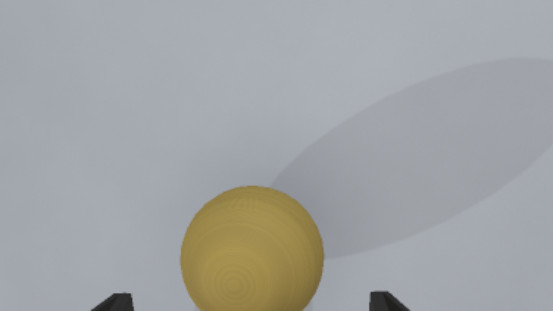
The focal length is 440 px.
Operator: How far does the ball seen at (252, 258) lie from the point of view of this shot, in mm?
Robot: 148 millimetres.
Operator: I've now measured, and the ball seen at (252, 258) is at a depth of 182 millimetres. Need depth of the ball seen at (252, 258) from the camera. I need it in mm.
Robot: 182 millimetres.
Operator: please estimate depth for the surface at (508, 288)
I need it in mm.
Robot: 231 millimetres.
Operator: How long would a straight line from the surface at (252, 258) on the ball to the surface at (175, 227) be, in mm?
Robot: 92 millimetres.
